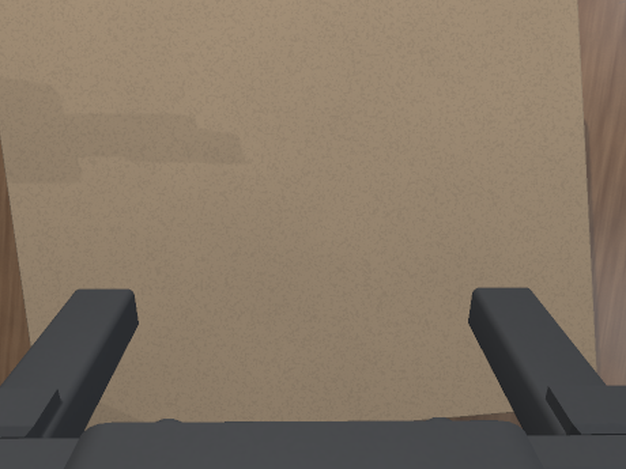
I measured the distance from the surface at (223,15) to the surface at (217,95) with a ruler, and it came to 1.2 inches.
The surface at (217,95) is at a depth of 7.5 inches.
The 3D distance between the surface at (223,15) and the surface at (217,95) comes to 1.2 inches.
